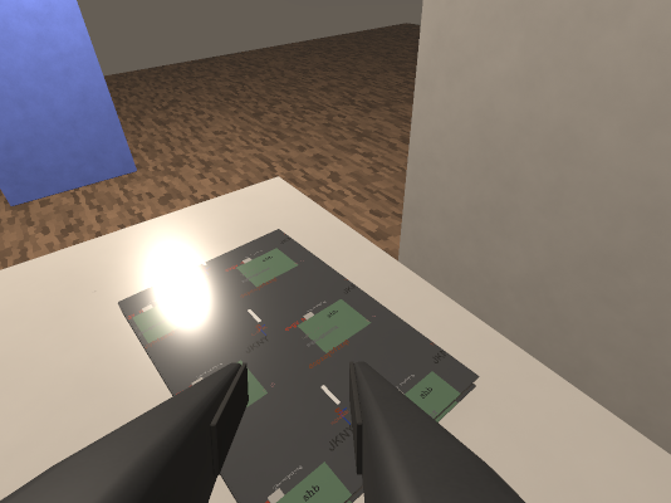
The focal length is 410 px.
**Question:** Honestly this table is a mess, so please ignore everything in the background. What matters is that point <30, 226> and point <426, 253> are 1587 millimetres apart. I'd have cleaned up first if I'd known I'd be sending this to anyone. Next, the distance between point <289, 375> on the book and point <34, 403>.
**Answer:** About 160 millimetres.

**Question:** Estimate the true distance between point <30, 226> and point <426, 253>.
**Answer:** 1587 millimetres.

